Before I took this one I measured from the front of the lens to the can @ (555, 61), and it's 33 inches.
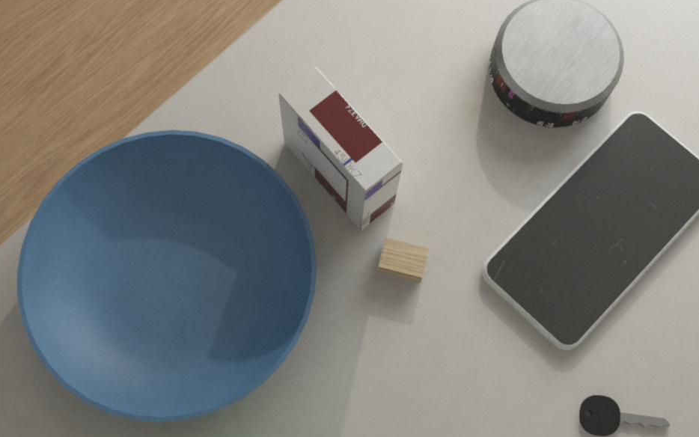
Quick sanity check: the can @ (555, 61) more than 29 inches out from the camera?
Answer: Yes.
